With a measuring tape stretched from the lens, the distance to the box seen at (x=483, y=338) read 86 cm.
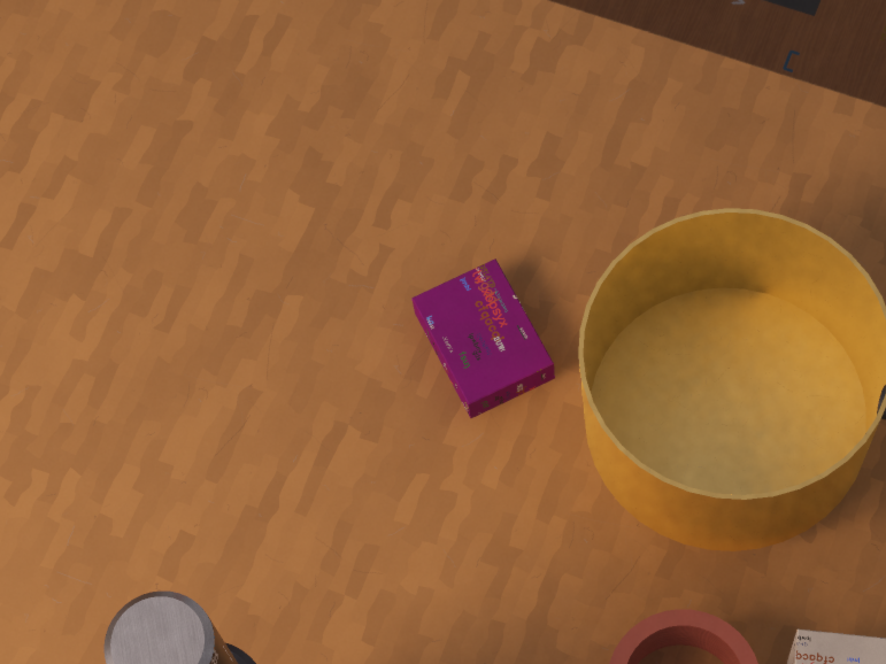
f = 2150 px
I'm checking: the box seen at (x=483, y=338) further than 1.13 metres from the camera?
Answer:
nope
